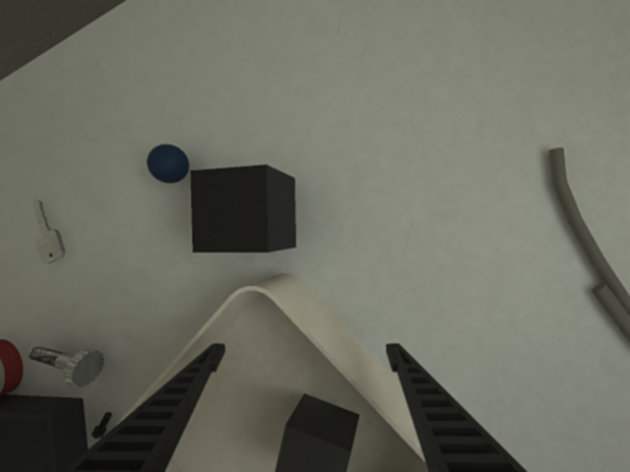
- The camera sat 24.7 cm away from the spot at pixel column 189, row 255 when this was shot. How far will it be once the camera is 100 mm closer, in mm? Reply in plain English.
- It works out to 147 mm.
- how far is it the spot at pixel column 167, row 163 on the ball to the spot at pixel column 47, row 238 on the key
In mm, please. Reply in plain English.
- I get 155 mm.
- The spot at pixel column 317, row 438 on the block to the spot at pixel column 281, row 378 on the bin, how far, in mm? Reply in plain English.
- 54 mm
